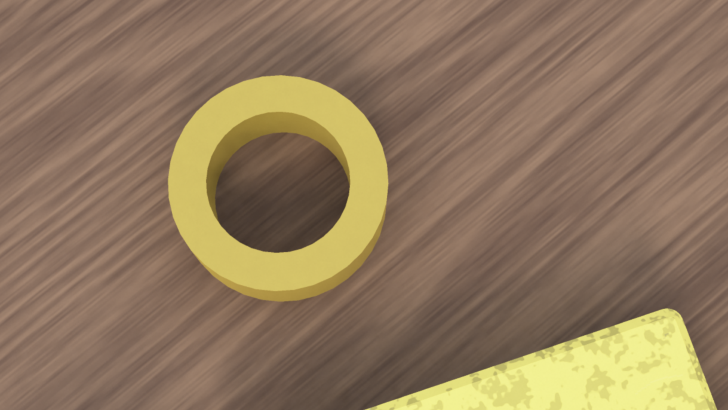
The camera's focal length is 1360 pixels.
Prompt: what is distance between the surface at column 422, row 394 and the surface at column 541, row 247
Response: 5.3 centimeters

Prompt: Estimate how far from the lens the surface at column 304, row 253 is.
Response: 29.9 centimeters

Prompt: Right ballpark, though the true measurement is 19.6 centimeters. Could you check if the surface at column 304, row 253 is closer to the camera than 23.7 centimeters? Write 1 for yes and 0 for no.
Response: 1

